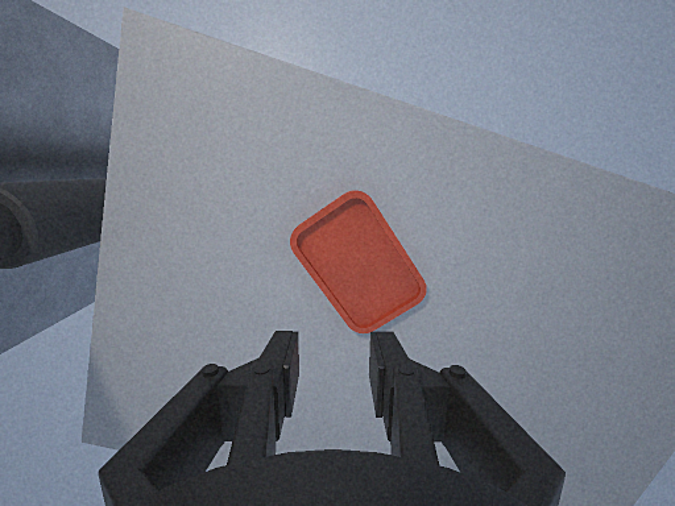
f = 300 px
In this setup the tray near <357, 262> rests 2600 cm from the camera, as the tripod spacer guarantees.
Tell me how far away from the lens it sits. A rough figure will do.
That 2600 cm doesn't fit this picture. I'd estimate 34 cm.
